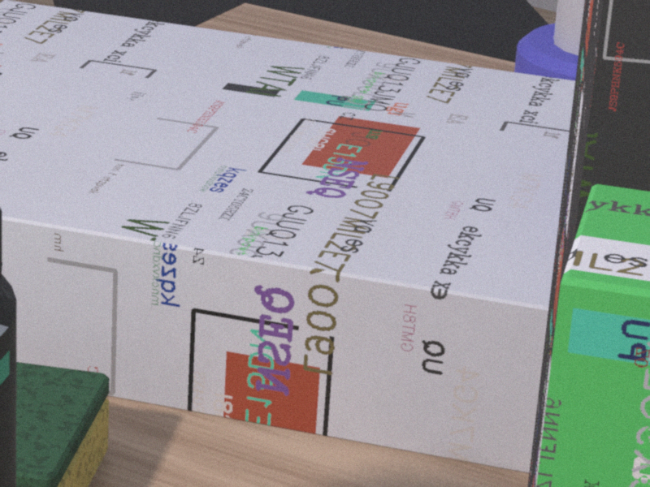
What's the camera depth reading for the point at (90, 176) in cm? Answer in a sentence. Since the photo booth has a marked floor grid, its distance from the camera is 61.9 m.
About 61.9 cm, going by the photo. Is 61.9 m a typo?

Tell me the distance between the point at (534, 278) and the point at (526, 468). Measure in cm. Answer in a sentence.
The distance is about 5.4 cm.

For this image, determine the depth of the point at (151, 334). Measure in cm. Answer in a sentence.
That's 58.9 cm.

